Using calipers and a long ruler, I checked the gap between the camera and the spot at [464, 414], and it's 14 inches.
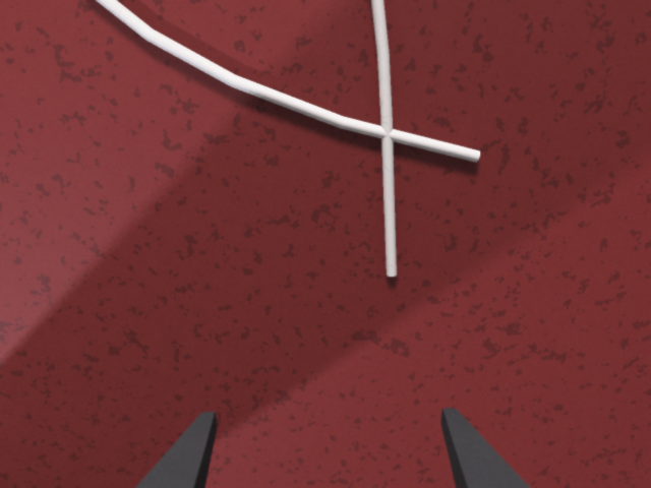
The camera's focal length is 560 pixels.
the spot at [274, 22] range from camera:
10.2 inches
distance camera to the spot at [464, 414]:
14 inches
